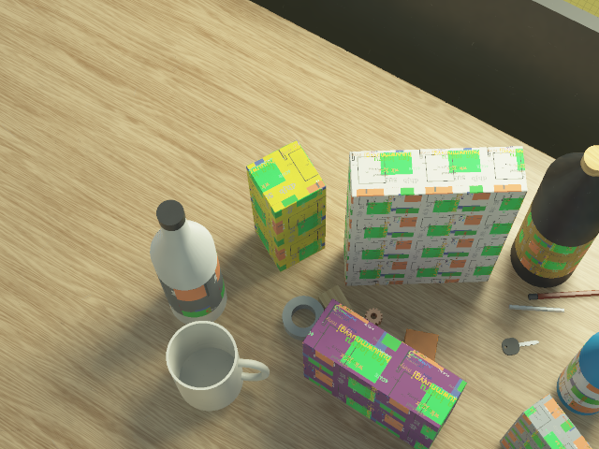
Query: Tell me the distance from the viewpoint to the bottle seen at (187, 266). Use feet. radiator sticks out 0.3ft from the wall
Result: ~4.2ft
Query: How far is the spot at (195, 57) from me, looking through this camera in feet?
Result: ~5.3ft
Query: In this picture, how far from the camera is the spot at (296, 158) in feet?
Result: ~4.3ft
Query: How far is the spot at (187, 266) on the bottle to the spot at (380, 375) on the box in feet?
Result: ~0.8ft
